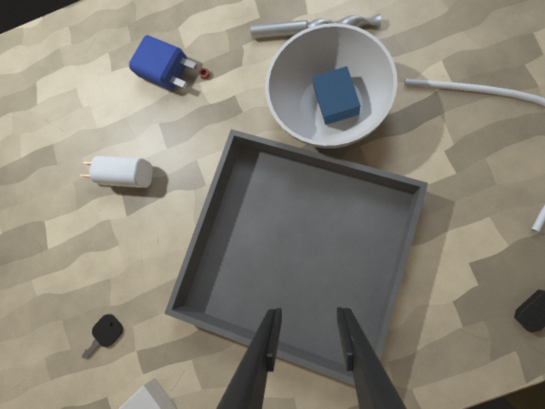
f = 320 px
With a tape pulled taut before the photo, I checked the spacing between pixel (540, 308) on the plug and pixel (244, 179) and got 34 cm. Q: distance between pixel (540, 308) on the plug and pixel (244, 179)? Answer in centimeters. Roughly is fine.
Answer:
34 cm.
